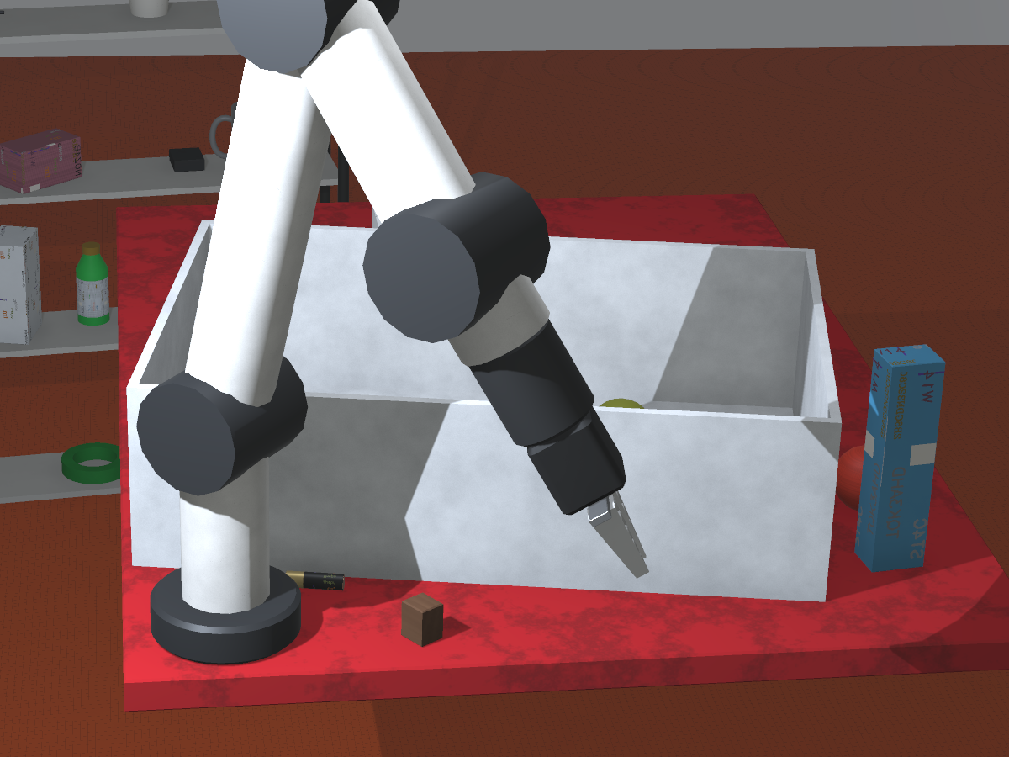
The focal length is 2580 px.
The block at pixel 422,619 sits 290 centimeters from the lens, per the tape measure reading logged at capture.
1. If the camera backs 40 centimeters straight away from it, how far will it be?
330 centimeters
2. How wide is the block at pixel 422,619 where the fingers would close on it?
5 centimeters
